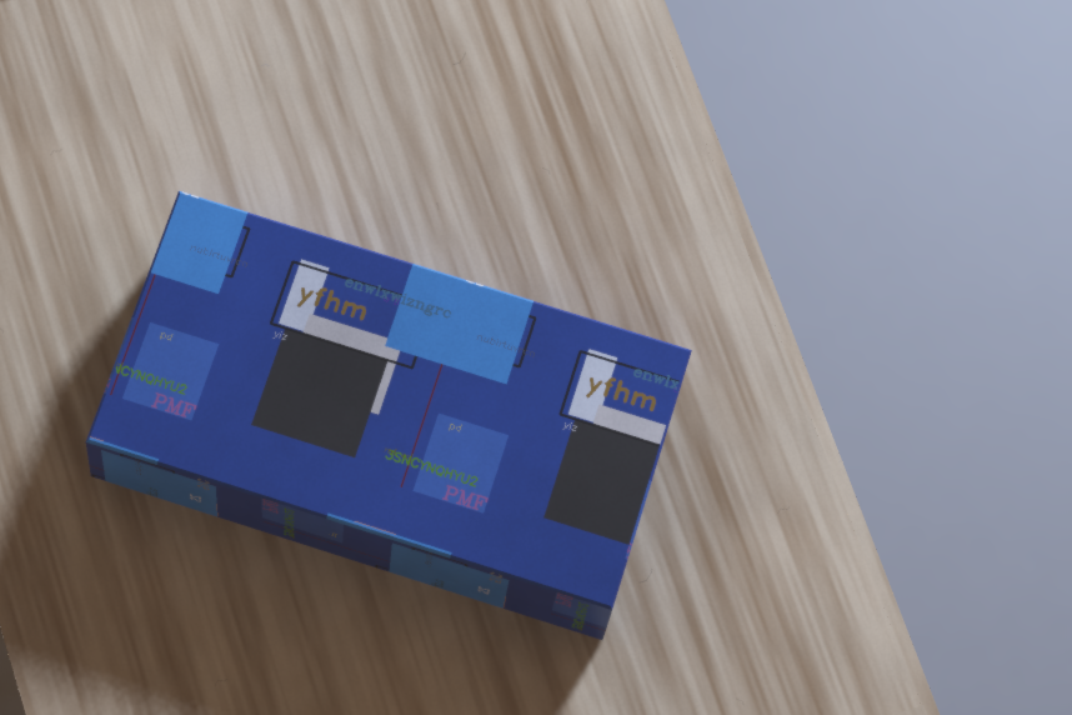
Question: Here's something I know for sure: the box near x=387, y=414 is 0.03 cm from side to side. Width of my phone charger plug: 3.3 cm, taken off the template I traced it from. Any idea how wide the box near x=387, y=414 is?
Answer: It looks closer to 8.5 cm, so I'd double-check that 0.03 cm.

